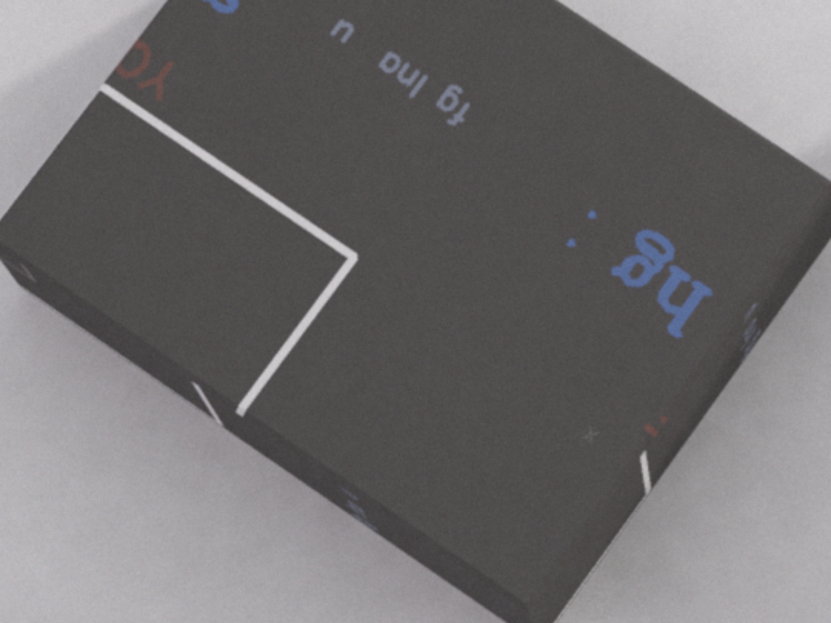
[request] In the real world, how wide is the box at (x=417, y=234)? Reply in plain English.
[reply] The box at (x=417, y=234) measures 90 mm across.
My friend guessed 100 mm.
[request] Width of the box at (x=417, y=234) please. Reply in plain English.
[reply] The box at (x=417, y=234) has a width of 90 mm.
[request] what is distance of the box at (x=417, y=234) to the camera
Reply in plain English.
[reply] The camera depth at the box at (x=417, y=234) is 493 mm.
